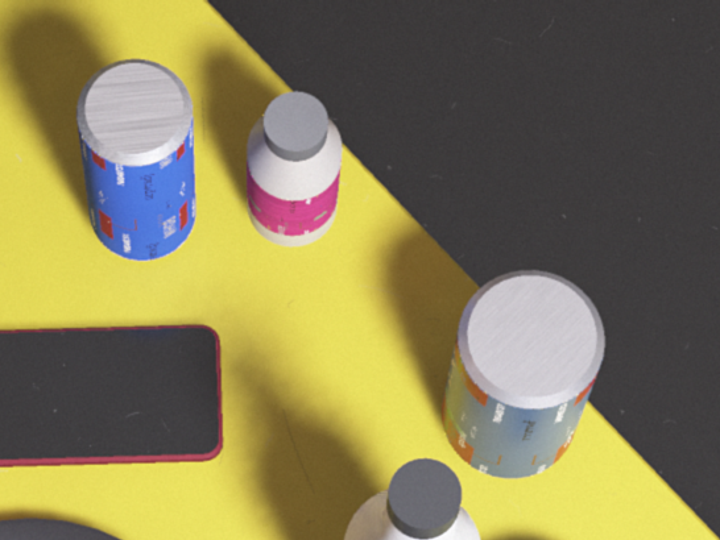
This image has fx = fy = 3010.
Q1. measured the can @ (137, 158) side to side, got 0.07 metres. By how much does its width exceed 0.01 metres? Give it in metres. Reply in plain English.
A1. That would be 0.06 metres.

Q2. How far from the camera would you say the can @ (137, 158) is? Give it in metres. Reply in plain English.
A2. That's 1.88 metres.

